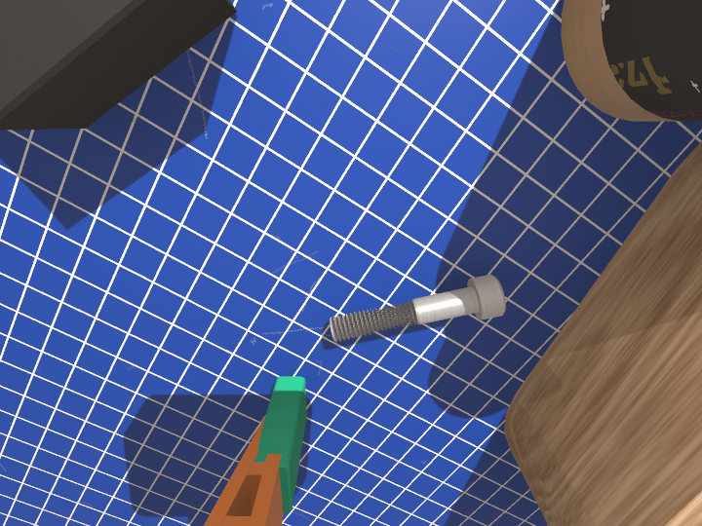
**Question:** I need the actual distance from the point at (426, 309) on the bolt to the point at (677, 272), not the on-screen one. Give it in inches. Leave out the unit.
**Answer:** 2.4

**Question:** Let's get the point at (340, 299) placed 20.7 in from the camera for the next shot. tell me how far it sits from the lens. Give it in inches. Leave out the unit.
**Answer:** 4.5

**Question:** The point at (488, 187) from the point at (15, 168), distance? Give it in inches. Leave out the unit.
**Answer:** 5.1

